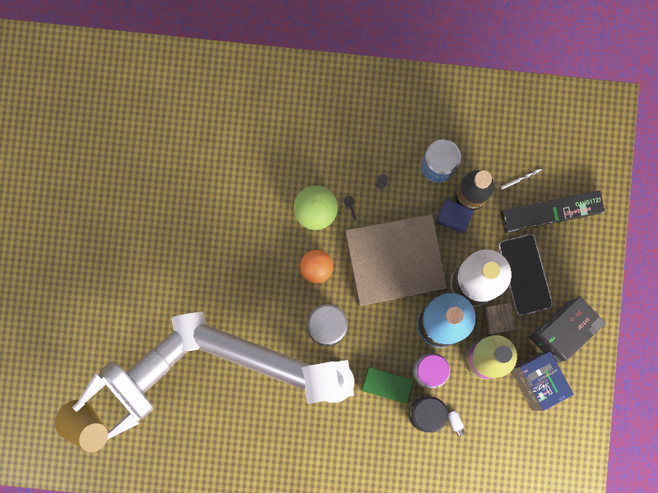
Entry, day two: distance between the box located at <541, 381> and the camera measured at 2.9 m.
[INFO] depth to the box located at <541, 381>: 2.9 m.
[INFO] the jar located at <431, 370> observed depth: 2.96 m.
